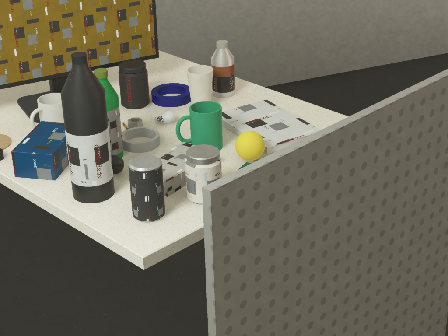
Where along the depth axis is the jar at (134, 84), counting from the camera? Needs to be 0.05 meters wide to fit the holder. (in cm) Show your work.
Actual span ≈ 7.2 cm
Edges: (119, 85), (148, 83)
Apparent span = √((148 − 119)² + (85 − 83)²) = 29 px
Focal length ≈ 880 px
Depth = focal length × actual span / apparent span = 880 × 7.2 / 29 = 218.5 cm
